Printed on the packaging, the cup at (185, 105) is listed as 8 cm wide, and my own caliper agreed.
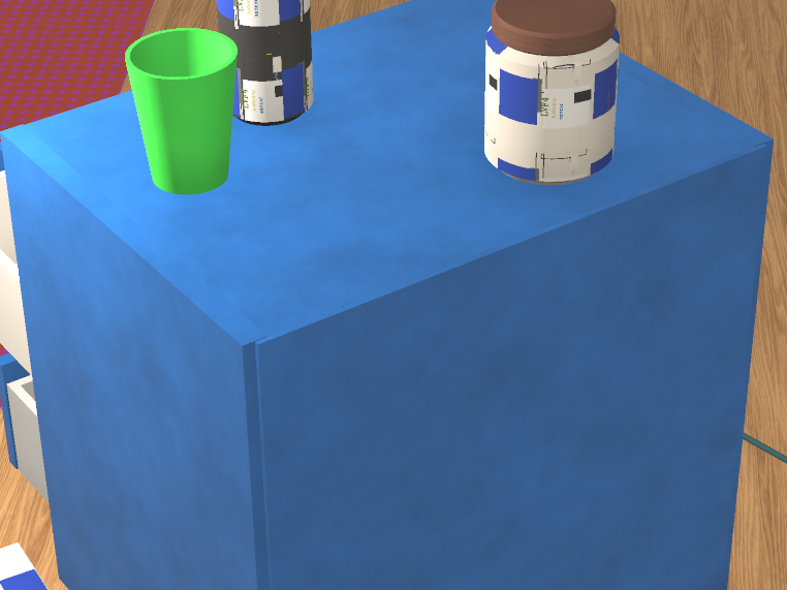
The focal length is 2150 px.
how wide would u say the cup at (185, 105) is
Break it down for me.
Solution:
Actual size = 8.0 cm (given)
No estimate is needed, so the answer is 8.0 cm.
